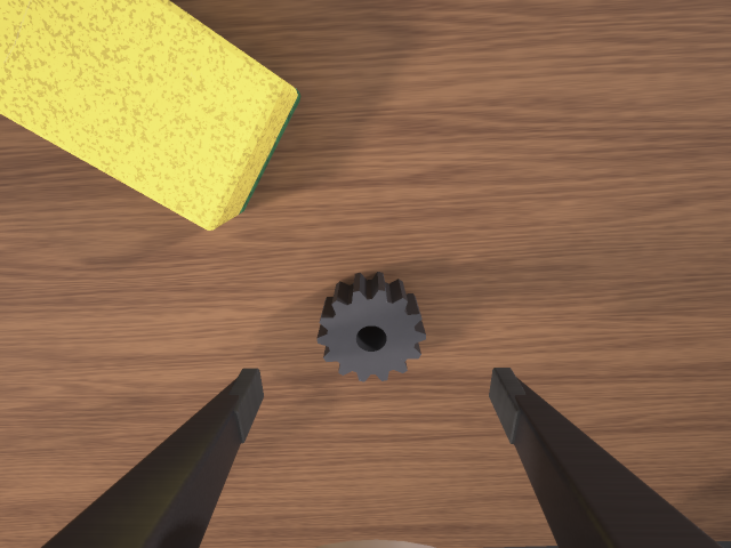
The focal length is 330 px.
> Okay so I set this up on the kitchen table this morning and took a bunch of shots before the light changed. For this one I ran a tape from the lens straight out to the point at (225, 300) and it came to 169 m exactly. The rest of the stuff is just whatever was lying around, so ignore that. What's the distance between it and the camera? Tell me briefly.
It looks closer to 169 mm, so I'd double-check that 169 m.
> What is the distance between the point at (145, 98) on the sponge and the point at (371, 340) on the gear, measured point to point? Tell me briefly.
Around 129 mm.
